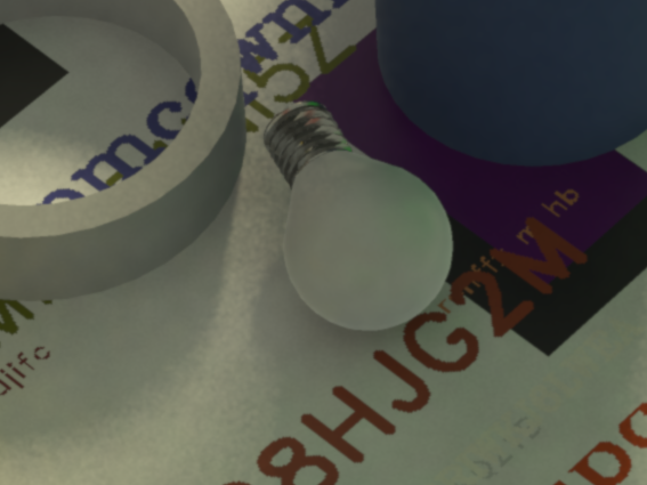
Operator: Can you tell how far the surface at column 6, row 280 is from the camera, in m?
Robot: 0.991
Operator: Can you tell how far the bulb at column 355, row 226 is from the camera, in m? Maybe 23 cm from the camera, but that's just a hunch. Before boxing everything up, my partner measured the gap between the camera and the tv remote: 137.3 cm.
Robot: 0.96
